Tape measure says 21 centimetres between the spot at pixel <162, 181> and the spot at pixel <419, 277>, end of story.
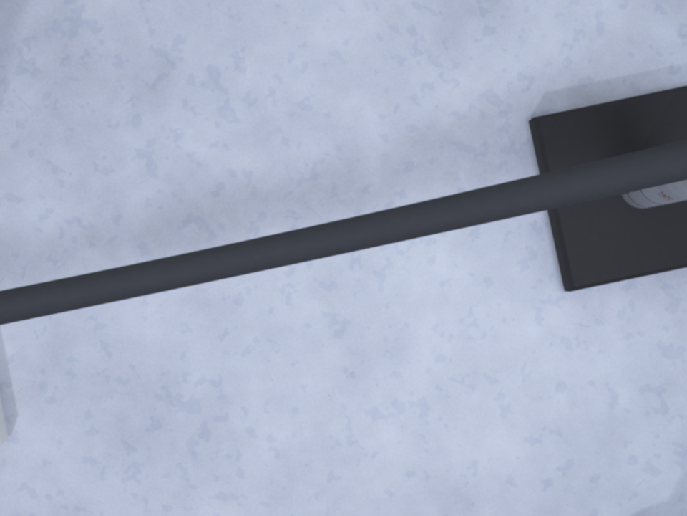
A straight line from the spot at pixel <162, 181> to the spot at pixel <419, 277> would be 21 centimetres long.
